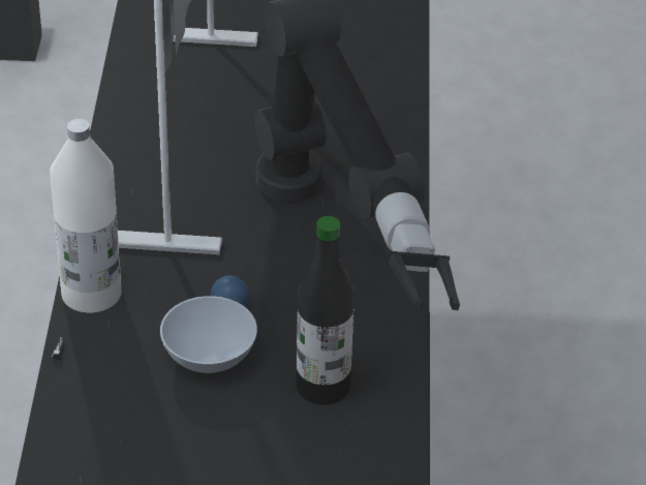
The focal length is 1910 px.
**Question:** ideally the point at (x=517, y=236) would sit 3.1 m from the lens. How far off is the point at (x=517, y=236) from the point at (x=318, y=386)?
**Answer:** Around 1.56 m.

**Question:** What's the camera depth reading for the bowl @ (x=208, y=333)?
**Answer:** Around 2.74 m.

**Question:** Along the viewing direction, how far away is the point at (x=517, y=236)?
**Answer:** Depth: 4.11 m.

